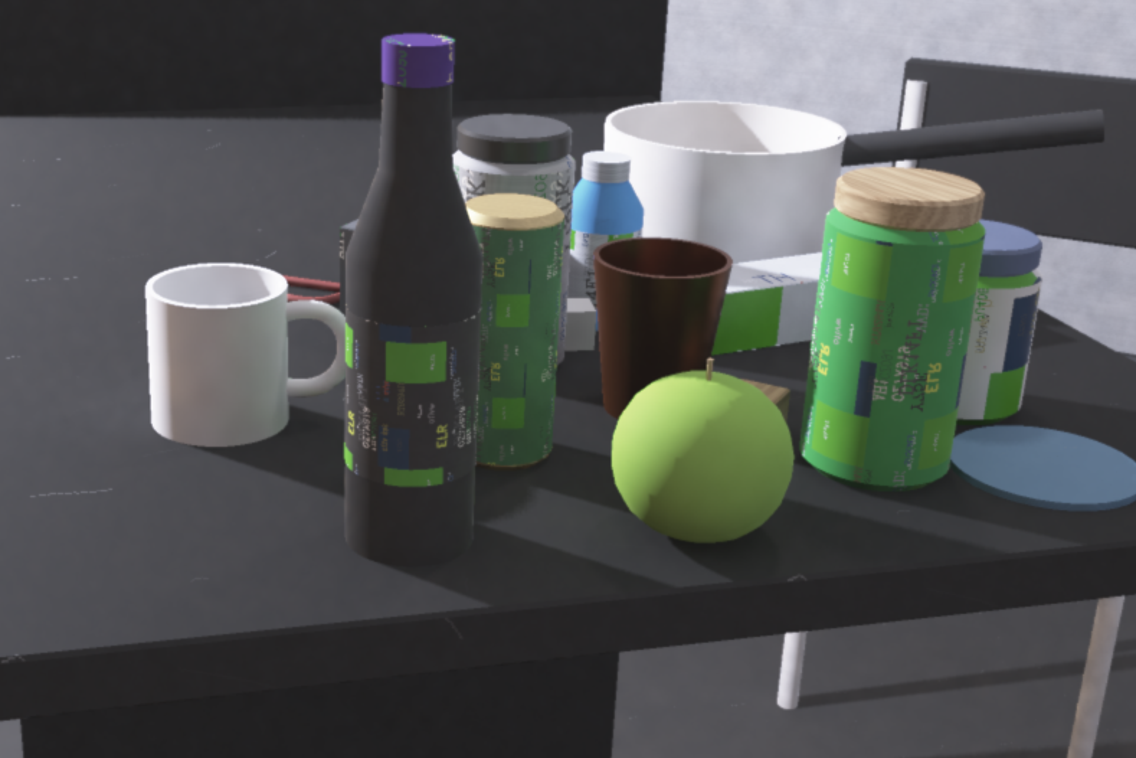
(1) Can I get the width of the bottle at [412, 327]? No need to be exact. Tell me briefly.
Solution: 2 inches or so.
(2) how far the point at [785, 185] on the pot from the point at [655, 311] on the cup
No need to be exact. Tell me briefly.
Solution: Just about 11 inches.
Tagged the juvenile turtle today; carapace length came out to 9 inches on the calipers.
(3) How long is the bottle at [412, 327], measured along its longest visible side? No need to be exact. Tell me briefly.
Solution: Maybe 9 inches.
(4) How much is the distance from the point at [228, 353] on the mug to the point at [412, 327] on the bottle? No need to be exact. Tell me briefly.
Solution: I'd say 7 inches.
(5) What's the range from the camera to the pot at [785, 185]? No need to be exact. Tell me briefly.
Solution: About 42 inches.
